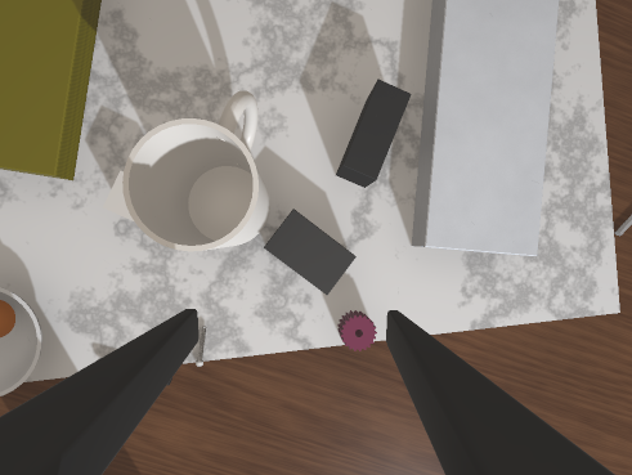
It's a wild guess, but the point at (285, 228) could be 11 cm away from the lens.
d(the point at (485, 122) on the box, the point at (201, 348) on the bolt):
30 cm
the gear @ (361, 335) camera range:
28 cm
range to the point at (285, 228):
26 cm
